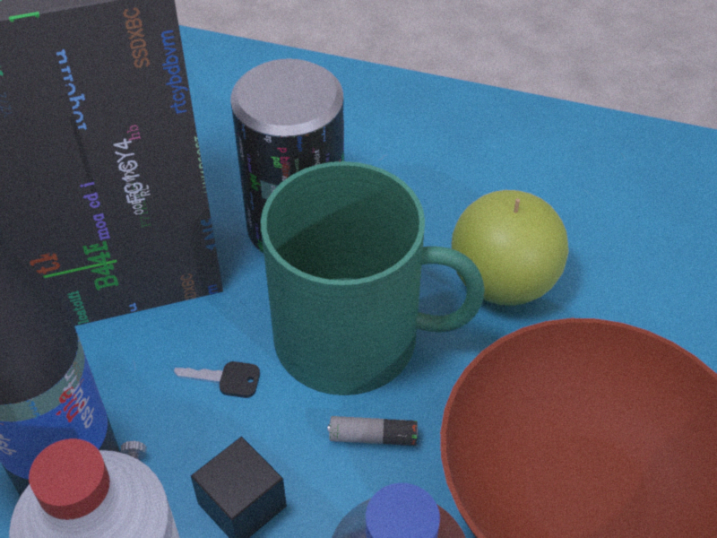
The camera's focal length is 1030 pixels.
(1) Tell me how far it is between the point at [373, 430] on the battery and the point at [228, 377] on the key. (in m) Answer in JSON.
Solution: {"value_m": 0.096}
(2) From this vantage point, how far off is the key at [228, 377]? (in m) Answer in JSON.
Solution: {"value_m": 0.617}
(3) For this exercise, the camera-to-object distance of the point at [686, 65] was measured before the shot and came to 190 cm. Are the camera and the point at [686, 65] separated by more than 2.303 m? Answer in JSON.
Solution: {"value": false}
